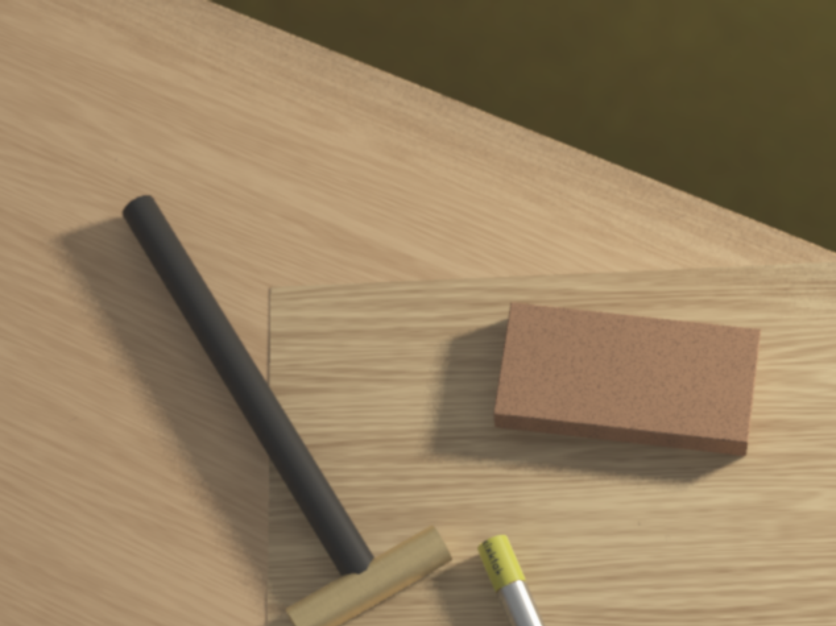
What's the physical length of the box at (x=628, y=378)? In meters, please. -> 0.17 m
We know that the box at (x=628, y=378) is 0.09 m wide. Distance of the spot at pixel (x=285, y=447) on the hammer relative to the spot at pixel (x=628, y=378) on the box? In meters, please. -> 0.24 m
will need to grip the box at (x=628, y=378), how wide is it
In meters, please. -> 0.09 m
